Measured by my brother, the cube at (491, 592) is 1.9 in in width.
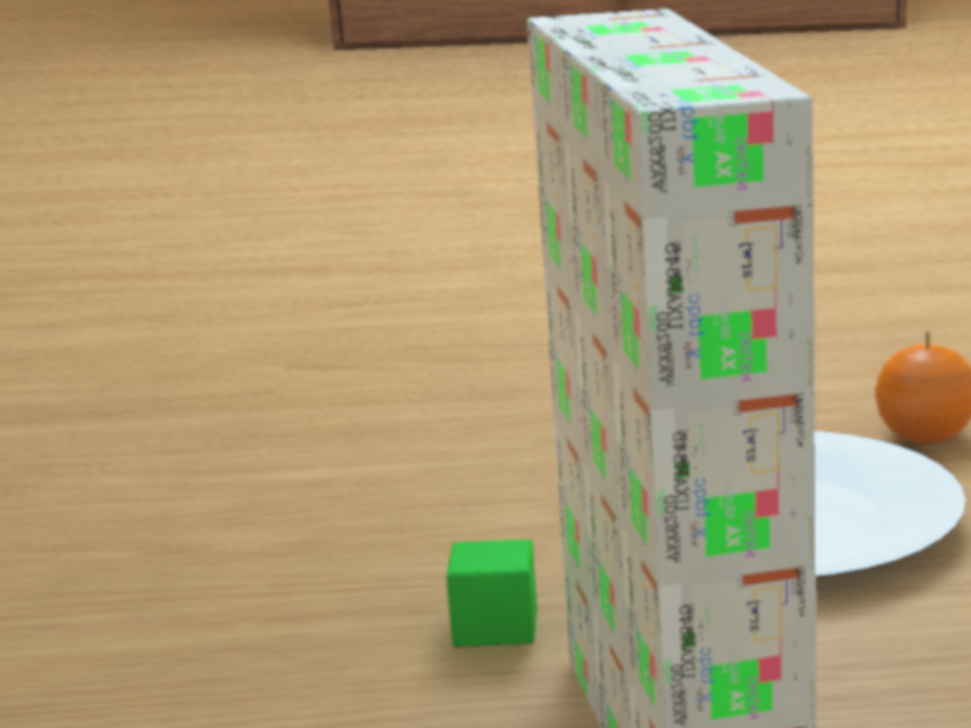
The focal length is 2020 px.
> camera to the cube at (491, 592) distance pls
44 in
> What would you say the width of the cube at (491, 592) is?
1.9 in
